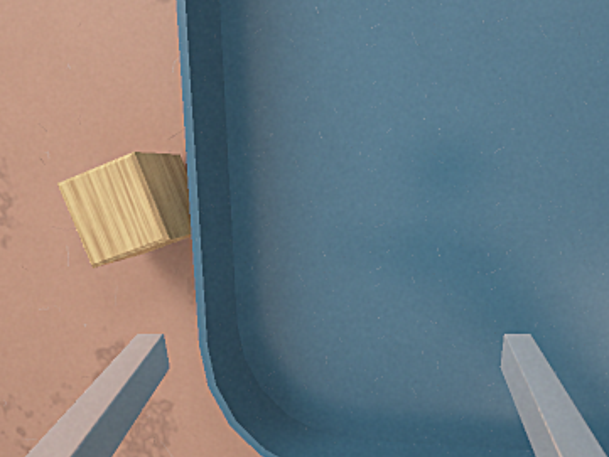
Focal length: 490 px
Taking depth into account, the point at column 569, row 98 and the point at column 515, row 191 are 42 millimeters apart.
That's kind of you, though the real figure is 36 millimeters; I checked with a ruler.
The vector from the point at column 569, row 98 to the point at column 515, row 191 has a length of 36 millimeters.
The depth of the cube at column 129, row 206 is 177 millimeters.
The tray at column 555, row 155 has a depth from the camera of 161 millimeters.
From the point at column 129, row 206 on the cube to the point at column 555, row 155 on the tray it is 148 millimeters.
